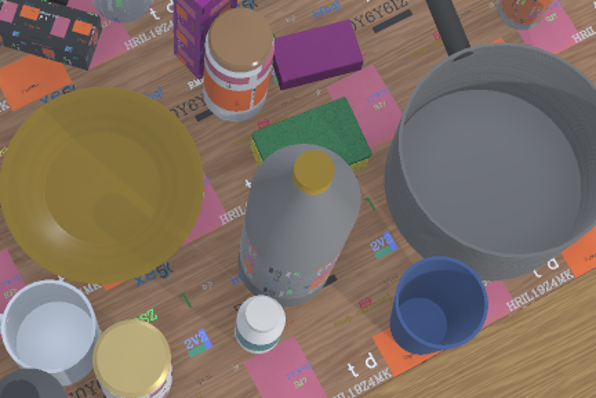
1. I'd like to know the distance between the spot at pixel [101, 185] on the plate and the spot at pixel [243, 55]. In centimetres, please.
21
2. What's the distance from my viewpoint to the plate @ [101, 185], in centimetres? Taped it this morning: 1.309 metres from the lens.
130.9
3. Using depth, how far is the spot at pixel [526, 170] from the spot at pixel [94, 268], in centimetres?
42.7
